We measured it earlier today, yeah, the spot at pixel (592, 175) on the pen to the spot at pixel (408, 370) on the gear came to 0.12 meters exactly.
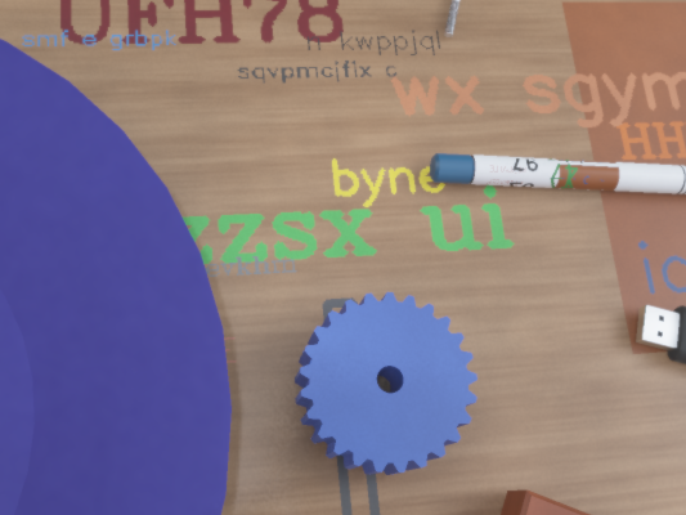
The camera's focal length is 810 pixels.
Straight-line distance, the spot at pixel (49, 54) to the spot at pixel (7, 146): 0.05 meters.
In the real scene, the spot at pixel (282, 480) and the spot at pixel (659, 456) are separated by 0.15 meters, point to point.
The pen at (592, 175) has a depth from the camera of 0.34 meters.
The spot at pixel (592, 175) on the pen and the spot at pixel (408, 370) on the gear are 0.12 meters apart.
